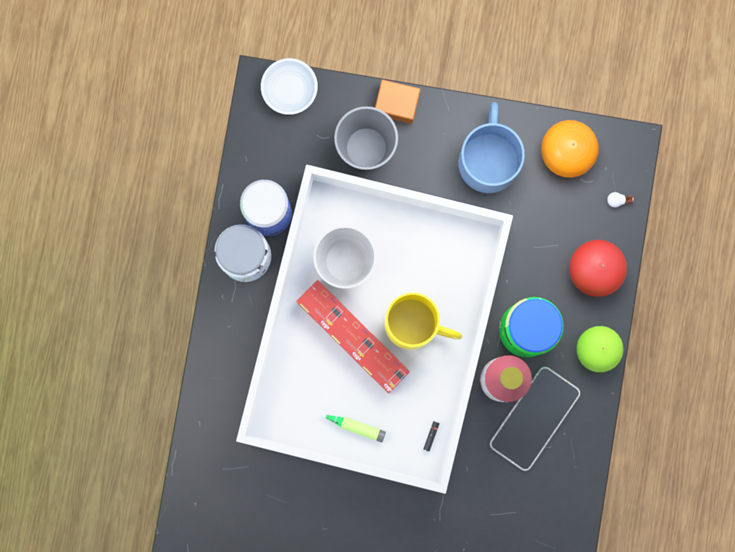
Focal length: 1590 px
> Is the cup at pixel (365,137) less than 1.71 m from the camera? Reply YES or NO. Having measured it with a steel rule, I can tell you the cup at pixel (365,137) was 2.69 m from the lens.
NO.
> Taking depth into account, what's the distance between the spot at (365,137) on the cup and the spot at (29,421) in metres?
1.25 m.
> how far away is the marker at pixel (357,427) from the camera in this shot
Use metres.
2.63 m.
